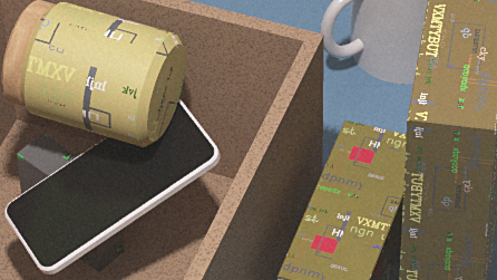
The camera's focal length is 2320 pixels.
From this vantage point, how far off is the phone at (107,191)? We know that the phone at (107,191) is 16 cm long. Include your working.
Actual size ≈ 16.0 cm (given)
Edges: (24, 243), (199, 125)
Size in pixels = √((199 - 24)² + (243 - 125)²) = 211 px
Distance from the camera = focal length × actual size / size in pixels = 2320 × 16.0 / 211 = 175.9 cm
